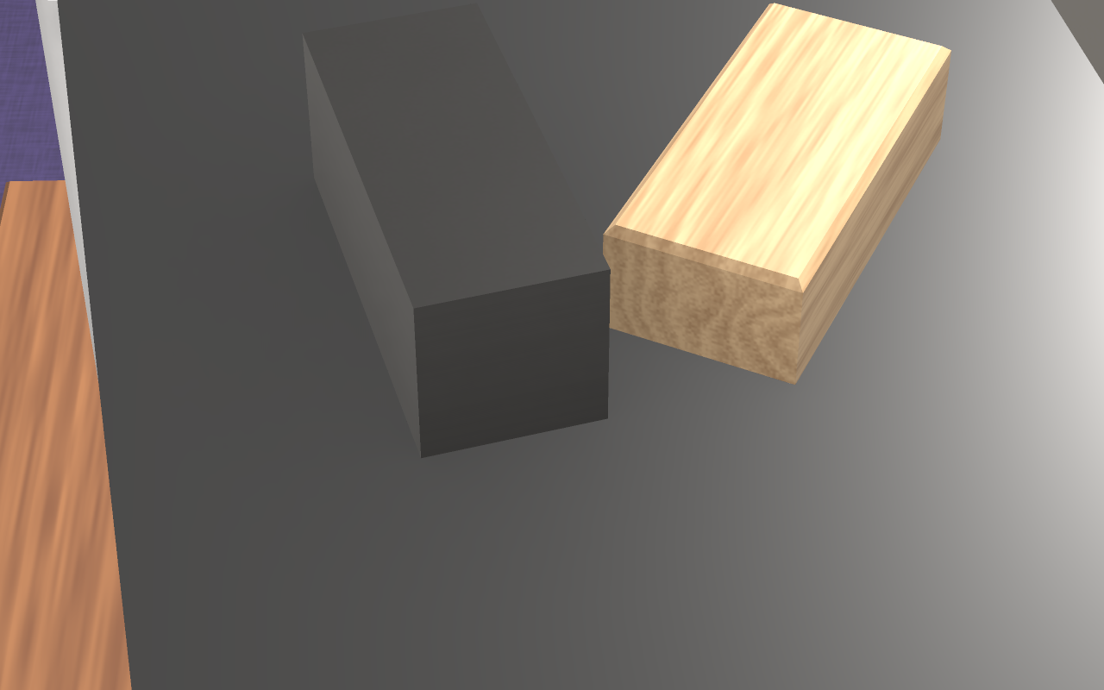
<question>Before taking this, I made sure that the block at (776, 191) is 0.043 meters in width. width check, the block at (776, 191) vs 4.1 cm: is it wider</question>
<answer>Yes</answer>
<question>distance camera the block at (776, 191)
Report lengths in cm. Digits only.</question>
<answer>45.1</answer>
